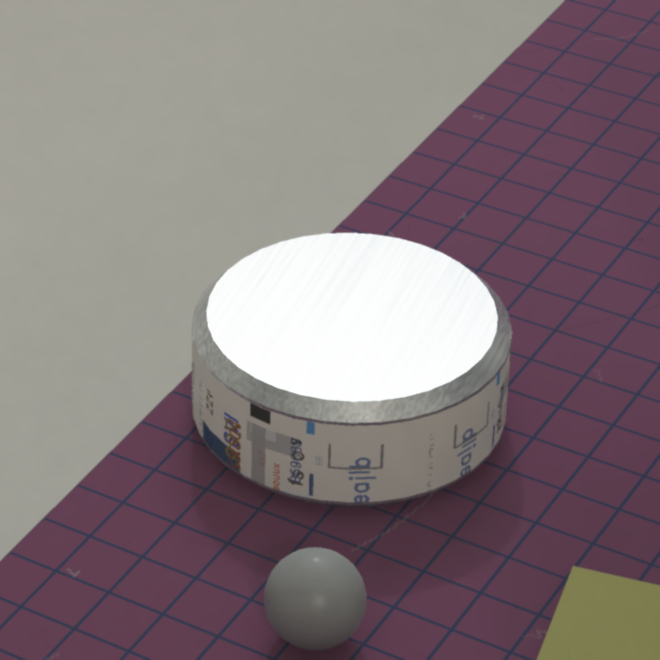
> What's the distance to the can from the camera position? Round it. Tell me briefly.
72 cm.
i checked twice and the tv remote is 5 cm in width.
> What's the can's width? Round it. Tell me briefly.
That'd be about 8 cm.
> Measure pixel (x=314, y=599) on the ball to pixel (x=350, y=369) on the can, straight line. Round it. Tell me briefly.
My estimate is 8 cm.
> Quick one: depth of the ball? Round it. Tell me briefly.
I'd say 67 cm.
